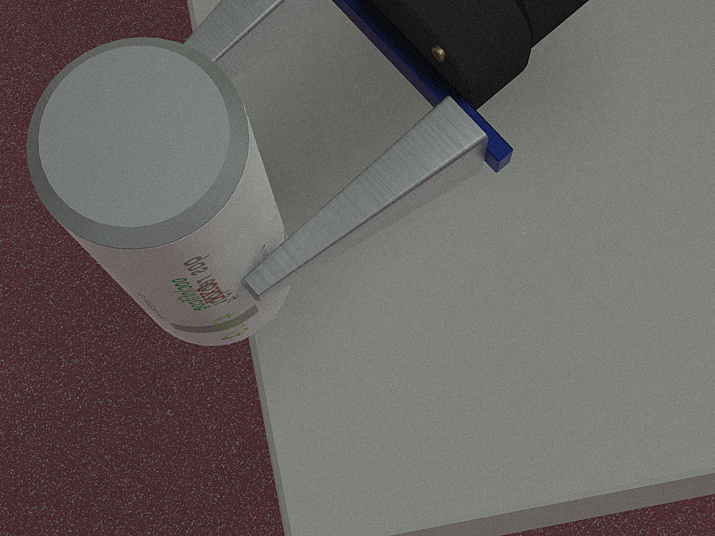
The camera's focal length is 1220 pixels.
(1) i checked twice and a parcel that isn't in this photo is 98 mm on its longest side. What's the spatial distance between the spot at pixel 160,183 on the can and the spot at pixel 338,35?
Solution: Roughly 368 mm
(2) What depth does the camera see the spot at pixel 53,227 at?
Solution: Roughly 1533 mm
